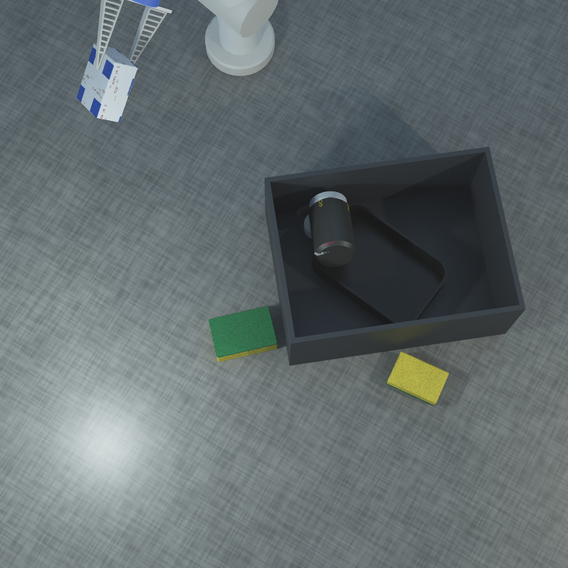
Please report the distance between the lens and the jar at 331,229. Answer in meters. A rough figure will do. 1.9
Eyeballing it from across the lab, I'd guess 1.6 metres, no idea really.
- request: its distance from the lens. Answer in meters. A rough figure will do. 1.9
